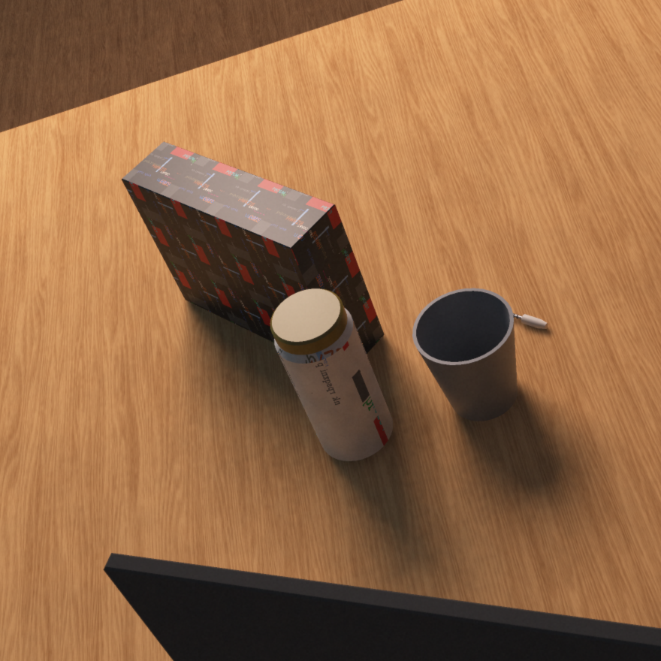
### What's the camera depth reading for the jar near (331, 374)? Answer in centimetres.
94.4 cm.

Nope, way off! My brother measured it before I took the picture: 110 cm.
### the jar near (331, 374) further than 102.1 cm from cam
Yes.

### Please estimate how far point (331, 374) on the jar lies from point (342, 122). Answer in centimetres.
56.7 cm.

